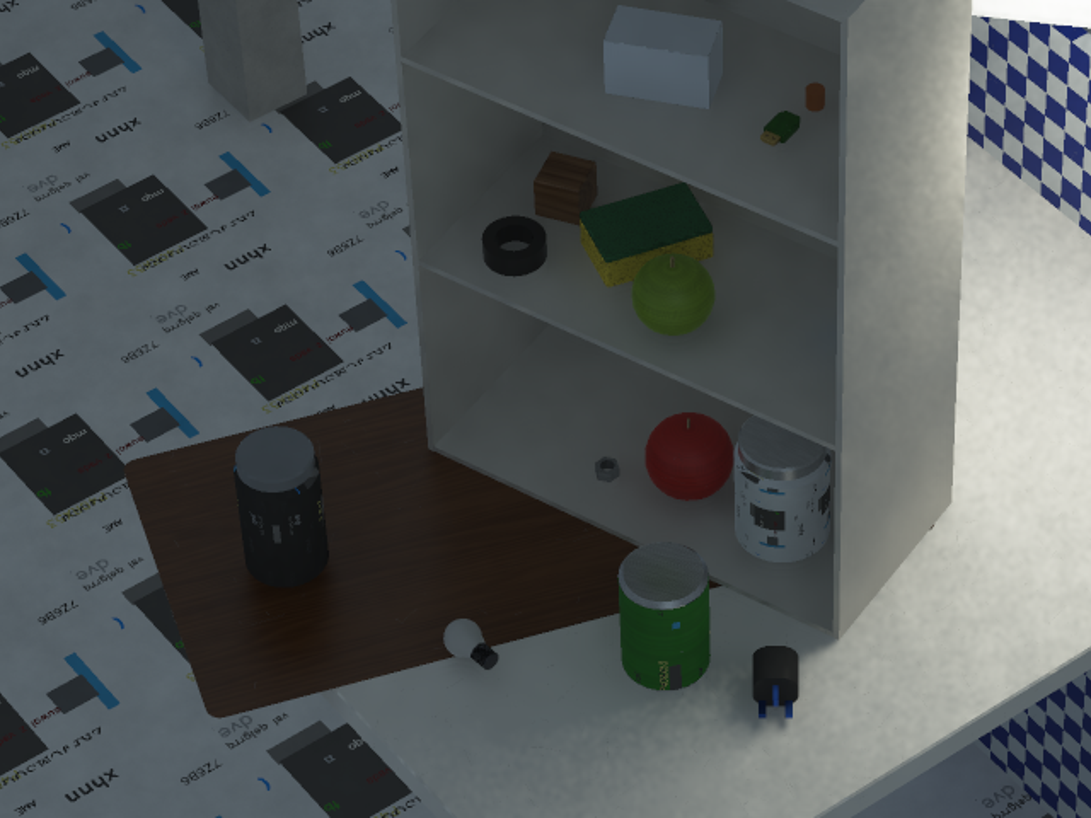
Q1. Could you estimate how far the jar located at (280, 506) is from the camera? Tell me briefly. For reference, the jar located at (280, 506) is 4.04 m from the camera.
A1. According to the information above, 4.04 m.

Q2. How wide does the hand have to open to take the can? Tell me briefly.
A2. 0.08 m

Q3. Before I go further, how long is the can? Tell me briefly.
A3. 0.14 m end to end.

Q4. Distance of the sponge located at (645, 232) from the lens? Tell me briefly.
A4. 4.03 m from the camera.

